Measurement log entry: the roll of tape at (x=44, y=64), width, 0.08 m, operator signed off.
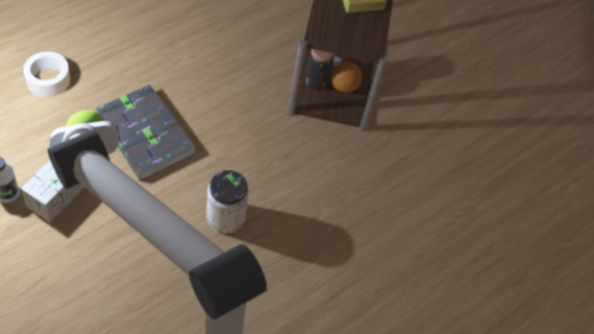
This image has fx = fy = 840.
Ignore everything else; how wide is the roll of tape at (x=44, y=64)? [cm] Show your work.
True size ≈ 8.0 cm (from the question)
No estimate is needed, so the answer is 8.0 cm.
